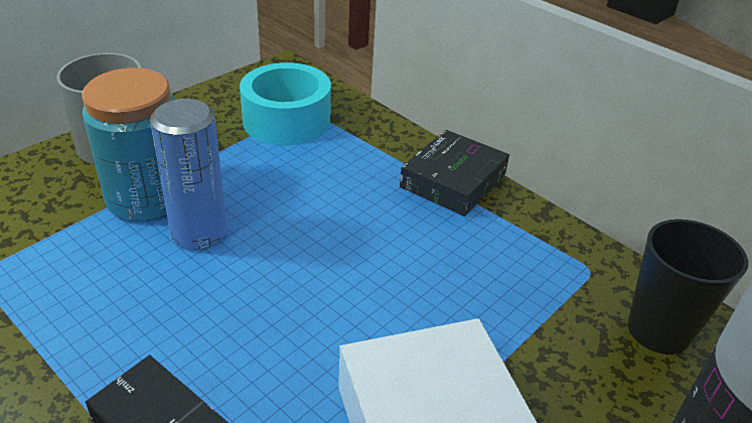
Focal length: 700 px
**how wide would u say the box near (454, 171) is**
Approx. 8.2 centimetres.

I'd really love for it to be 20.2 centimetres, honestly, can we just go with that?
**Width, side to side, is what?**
Approx. 8.2 centimetres.

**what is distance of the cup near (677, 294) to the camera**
Approx. 51.2 centimetres.

